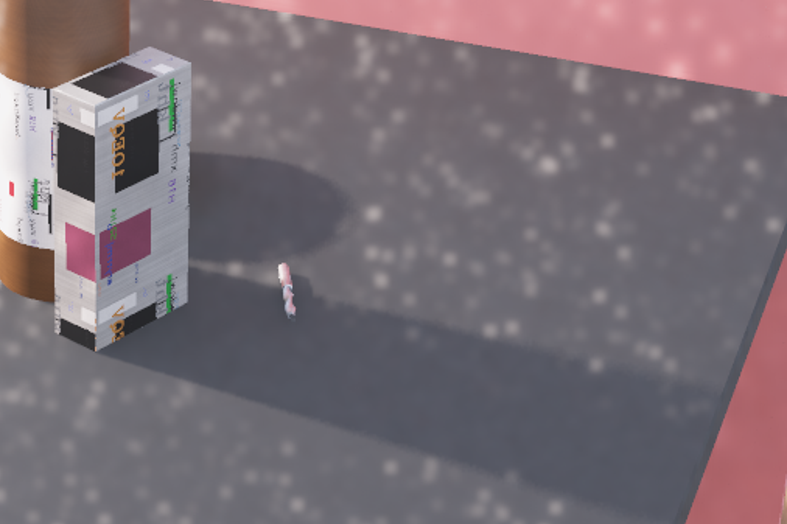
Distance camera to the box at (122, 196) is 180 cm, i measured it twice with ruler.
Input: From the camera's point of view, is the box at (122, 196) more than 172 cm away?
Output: yes
